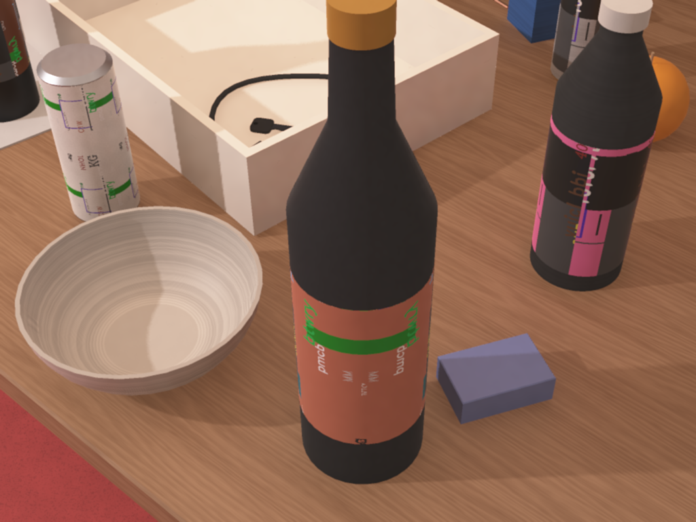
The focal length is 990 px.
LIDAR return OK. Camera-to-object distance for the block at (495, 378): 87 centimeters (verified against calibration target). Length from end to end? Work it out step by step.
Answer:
Distance from the camera = 87.0 cm, as given
Endpoints: (444, 391), (546, 363)
Size in the image = √((546 - 444)² + (391 - 363)²) = 106 px
Physical size = distance from the camera · size in the image / focal length = 87.0 · 106 / 990 = 9.3 cm
